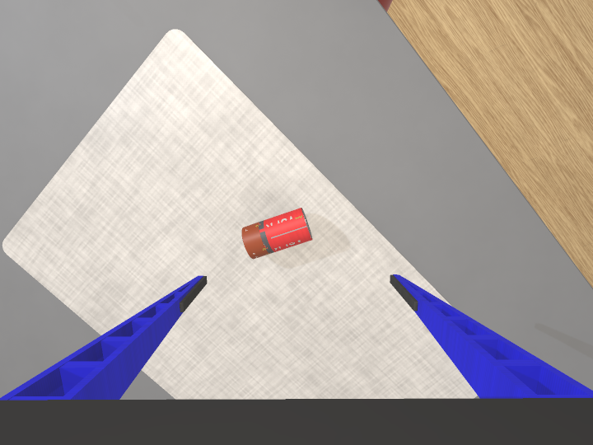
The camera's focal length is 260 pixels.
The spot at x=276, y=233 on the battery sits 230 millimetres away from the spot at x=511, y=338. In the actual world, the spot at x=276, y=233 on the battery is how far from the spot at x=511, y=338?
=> It comes to 230 millimetres.
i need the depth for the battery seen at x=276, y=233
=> Depth: 200 millimetres.
